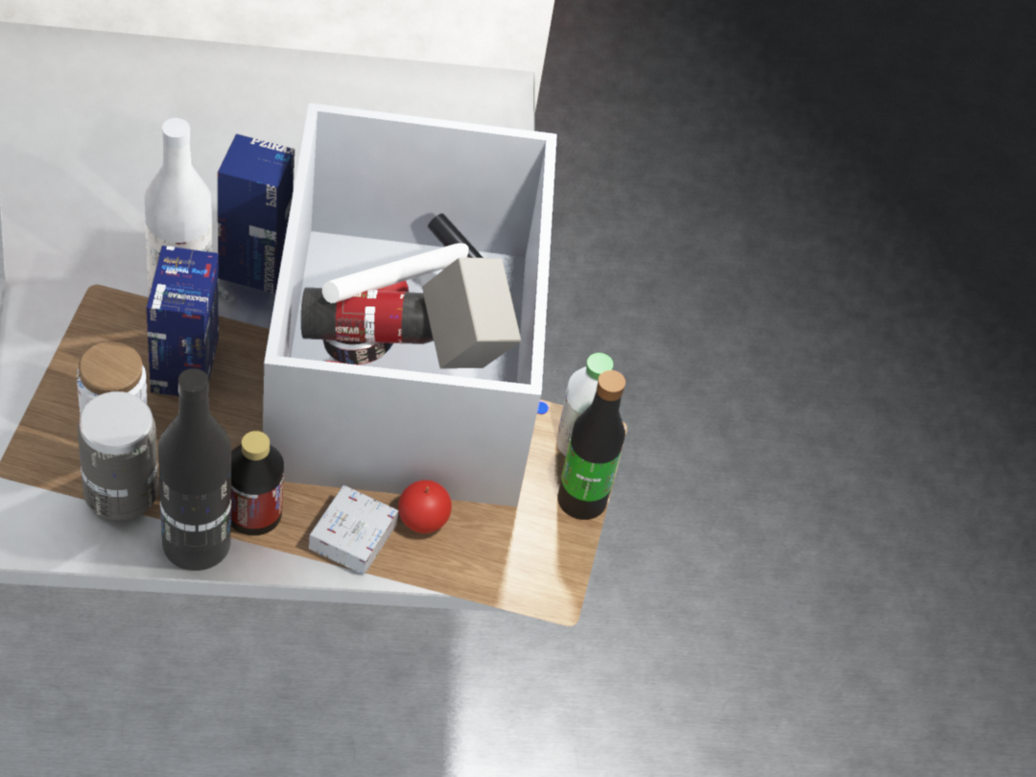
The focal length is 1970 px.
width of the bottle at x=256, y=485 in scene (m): 0.06
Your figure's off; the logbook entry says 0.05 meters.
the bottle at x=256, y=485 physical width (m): 0.05
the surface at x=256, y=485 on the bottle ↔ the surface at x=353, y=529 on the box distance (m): 0.12
